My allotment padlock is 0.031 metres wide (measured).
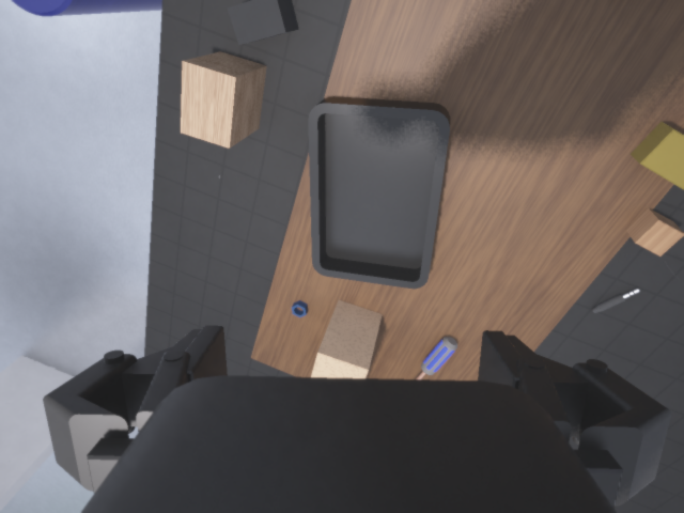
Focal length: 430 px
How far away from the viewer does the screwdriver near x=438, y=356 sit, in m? About 0.449 metres from the camera.
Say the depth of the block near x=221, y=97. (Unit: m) About 0.317 metres from the camera.
